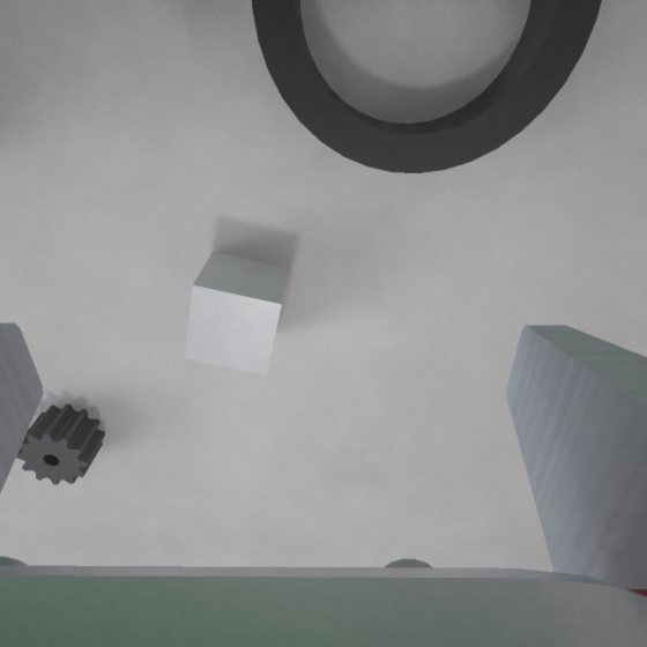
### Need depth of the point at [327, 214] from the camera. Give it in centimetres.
20

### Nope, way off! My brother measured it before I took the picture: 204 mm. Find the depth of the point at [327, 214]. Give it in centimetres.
20.4

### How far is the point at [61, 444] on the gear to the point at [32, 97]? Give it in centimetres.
15.5

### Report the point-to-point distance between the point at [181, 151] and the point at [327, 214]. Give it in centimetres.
6.2

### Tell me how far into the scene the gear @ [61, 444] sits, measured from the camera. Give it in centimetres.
24.2

